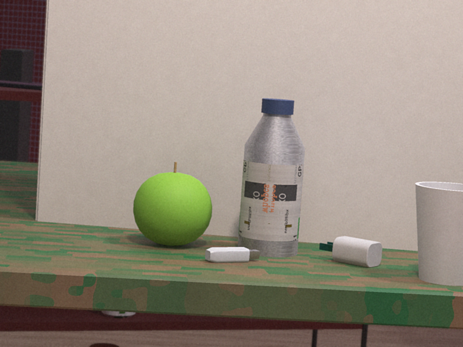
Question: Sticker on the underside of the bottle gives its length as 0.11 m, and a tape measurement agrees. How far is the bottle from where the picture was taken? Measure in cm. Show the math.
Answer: Actual span ≈ 11.0 cm, as given
Endpoints: (267, 256), (278, 99)
Span in pixels = sqrt((278 - 267)^2 + (256 - 99)^2) = 157 px
Focal length ≈ 1220 px
Distance = focal length * actual span / span in pixels = 1220 * 11.0 / 157 = 85.5 cm
